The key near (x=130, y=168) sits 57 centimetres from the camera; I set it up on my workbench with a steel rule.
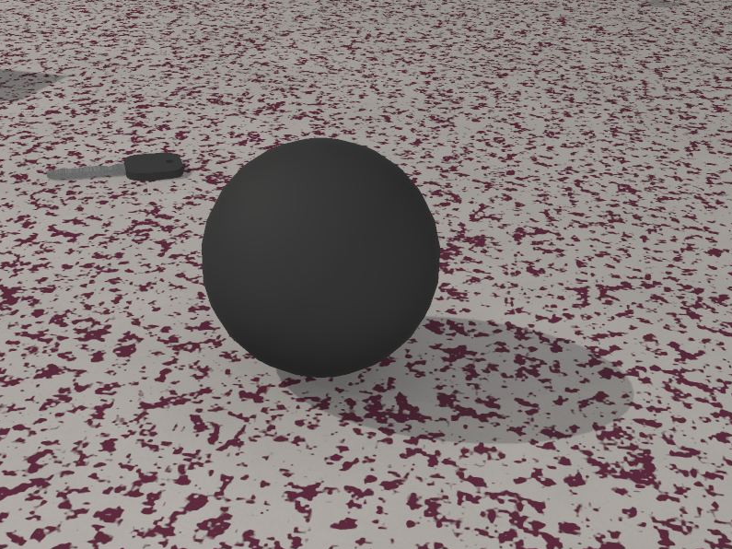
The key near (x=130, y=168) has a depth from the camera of 57 centimetres.
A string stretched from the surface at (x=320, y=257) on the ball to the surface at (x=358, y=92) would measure 41.3 centimetres.
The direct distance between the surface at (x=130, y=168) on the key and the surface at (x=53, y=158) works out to 5.5 centimetres.
